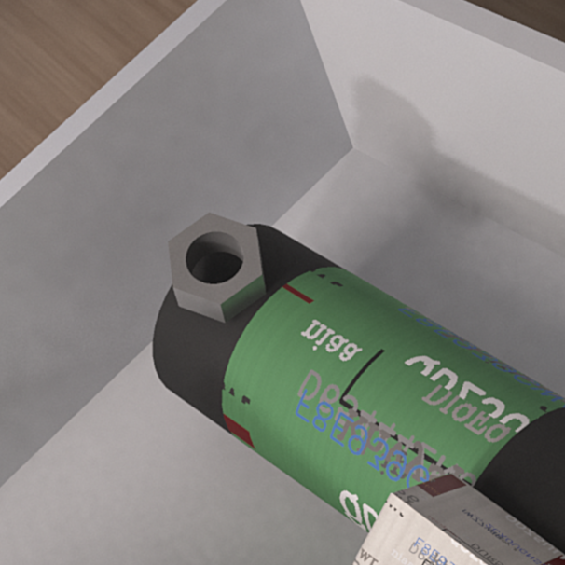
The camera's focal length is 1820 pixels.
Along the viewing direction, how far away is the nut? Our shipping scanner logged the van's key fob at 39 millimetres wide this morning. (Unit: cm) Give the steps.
Physical size ≈ 3.2 cm
Edges: (172, 273), (261, 261)
Apparent size = √((261 - 172)² + (273 - 261)²) = 90 px
Distance = focal length × physical size / apparent size = 1820 × 3.2 / 90 = 64.7 cm
